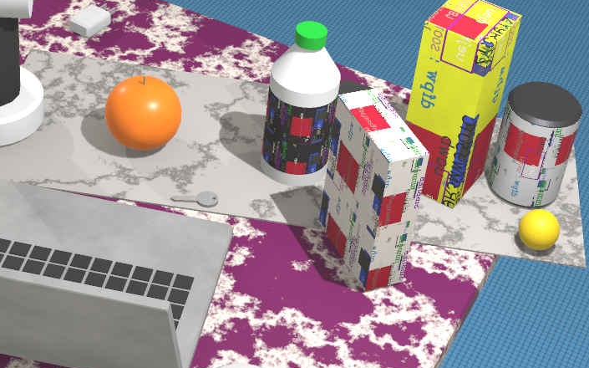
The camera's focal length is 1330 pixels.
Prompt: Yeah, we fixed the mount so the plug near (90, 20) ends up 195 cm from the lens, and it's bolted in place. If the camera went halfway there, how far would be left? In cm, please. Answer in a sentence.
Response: It works out to 97.5 cm.

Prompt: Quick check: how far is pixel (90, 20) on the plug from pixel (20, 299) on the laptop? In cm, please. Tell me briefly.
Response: 75.1 cm

